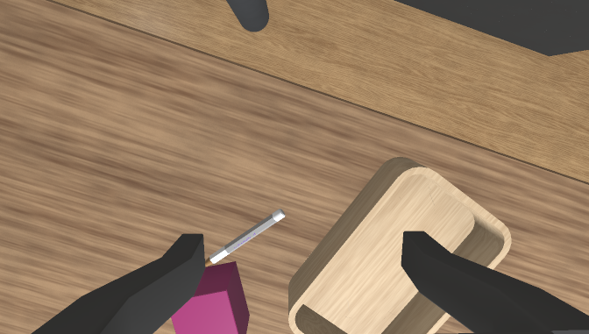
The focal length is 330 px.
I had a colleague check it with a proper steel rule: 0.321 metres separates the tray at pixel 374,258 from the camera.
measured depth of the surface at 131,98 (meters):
0.289
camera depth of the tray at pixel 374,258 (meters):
0.321
